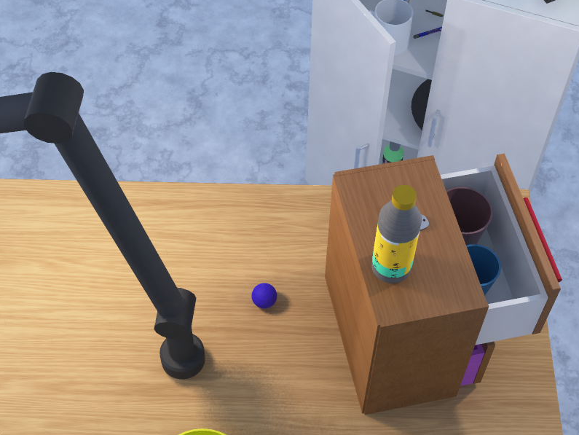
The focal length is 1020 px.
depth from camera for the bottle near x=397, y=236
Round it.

about 1.3 metres

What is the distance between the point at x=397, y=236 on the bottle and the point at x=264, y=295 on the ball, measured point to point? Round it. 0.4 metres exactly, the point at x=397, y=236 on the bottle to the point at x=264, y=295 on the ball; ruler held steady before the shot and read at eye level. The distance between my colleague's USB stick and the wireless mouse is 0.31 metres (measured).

0.4 metres

